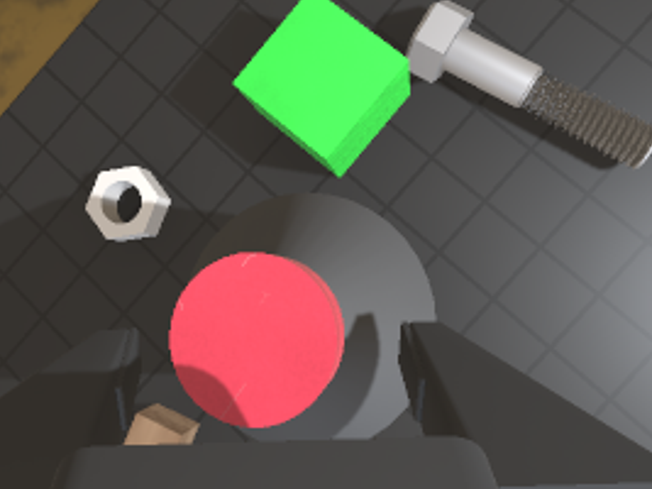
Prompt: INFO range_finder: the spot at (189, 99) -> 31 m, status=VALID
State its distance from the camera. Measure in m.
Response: About 0.326 m, going by the photo. Is 31 m a typo?

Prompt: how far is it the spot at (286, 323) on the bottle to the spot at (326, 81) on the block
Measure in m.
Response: roughly 0.168 m

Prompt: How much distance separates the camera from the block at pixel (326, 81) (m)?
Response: Looks like 0.266 m.

